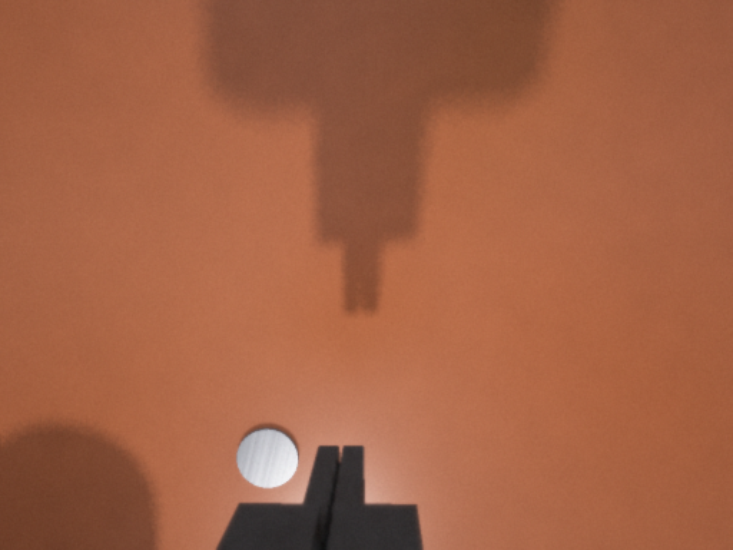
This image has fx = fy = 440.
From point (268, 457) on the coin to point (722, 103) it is 207mm.
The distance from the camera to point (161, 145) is 155mm.
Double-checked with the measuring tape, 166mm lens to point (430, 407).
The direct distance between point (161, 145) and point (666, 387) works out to 206mm.
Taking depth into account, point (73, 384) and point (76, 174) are 77mm apart.
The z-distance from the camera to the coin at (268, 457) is 166mm.
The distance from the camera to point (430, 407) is 166mm.
